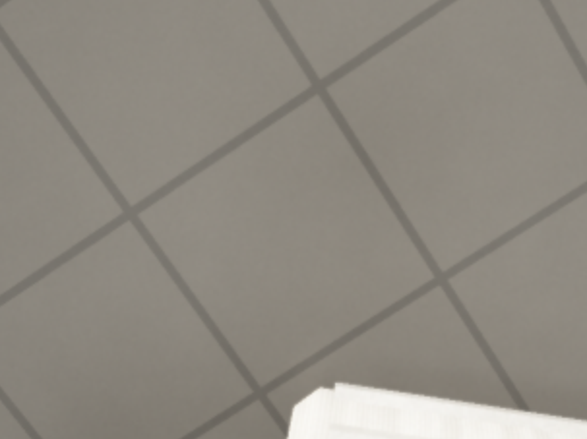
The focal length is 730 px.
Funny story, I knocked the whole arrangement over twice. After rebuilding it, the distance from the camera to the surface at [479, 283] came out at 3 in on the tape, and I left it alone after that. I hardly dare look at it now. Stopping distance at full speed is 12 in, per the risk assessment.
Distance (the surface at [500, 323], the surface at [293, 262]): 1 in
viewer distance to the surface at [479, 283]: 3 in
